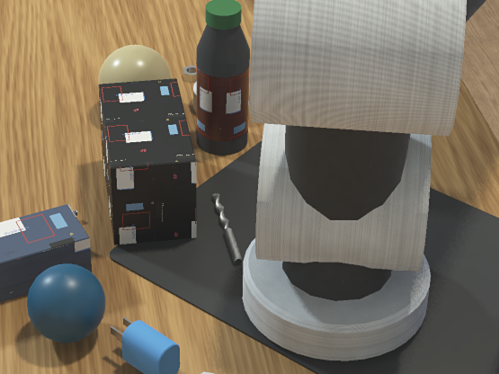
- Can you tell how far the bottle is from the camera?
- Looks like 1.093 m.
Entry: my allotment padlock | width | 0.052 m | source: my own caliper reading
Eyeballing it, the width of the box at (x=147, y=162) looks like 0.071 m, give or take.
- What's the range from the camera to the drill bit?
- Depth: 1.038 m.
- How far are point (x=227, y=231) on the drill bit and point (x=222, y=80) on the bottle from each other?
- Around 0.136 m, point to point.
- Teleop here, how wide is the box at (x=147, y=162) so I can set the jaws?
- About 0.07 m across.
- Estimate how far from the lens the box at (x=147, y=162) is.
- Its depth is about 0.995 m.
